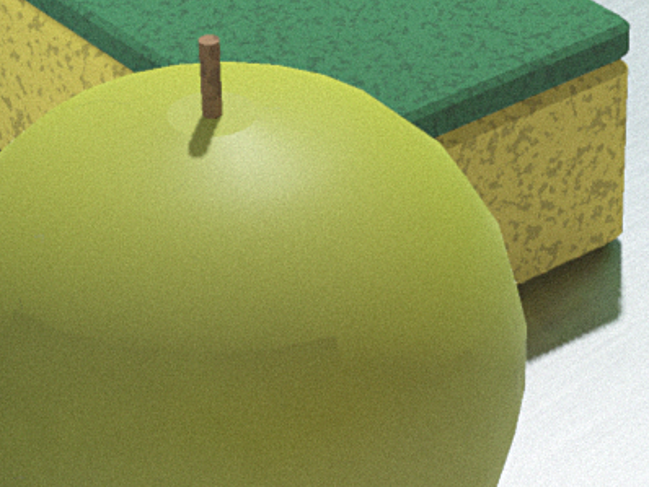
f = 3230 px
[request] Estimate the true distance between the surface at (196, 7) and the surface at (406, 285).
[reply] Straight line: 11.1 centimeters.
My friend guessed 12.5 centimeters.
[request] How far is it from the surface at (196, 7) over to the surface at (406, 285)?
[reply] 11.1 centimeters
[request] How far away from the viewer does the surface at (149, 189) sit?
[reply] 37.9 centimeters from the camera.
